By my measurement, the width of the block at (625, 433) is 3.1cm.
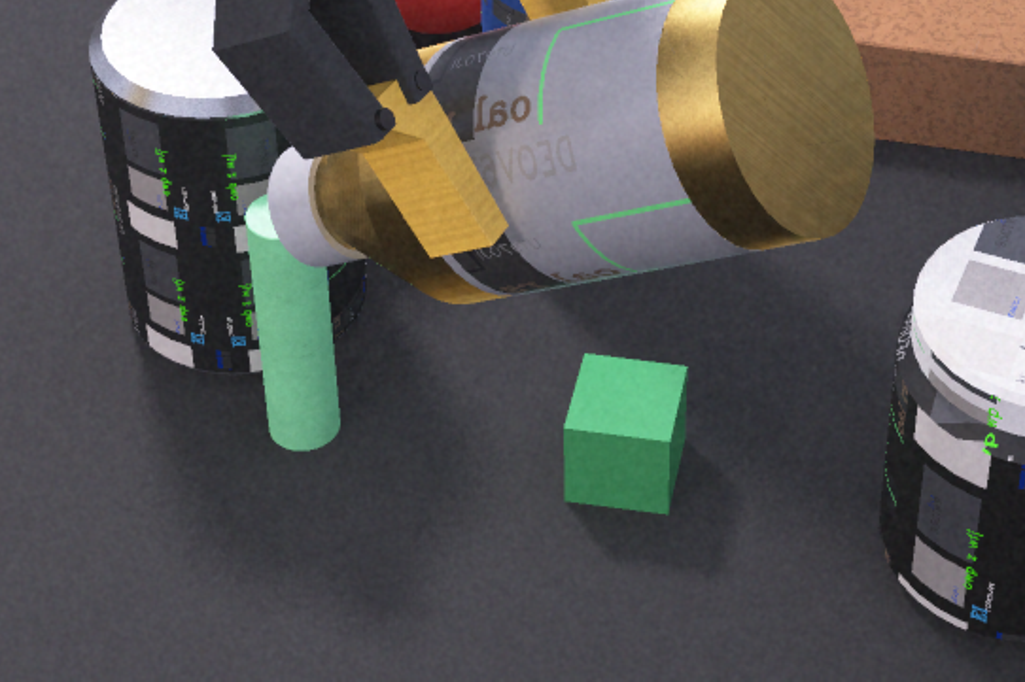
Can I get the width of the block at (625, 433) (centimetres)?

3.1 centimeters

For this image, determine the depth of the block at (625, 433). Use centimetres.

Approx. 63.6 centimeters

